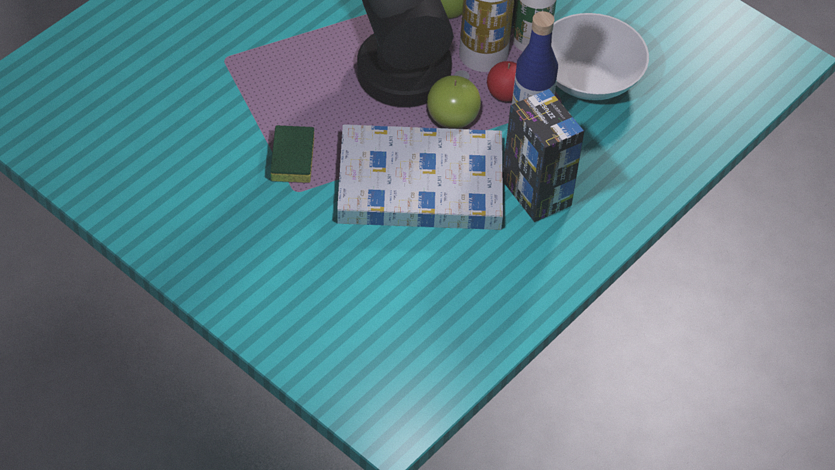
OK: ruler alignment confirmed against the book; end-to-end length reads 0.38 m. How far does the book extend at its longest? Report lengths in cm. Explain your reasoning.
Actual size ≈ 38.0 cm (as stated)
No estimate is needed, so the answer is 38.0 cm.
